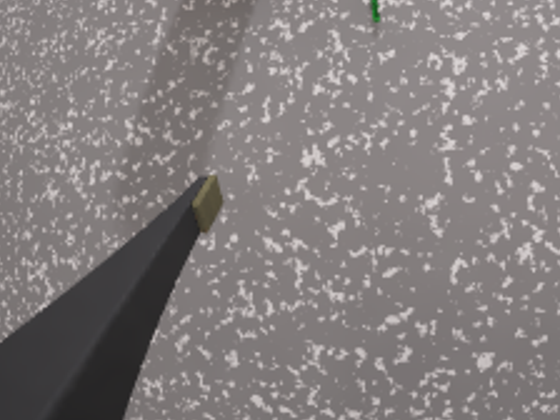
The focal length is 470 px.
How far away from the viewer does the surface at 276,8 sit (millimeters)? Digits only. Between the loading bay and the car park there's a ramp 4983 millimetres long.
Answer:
193
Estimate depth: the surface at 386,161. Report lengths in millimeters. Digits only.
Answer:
170
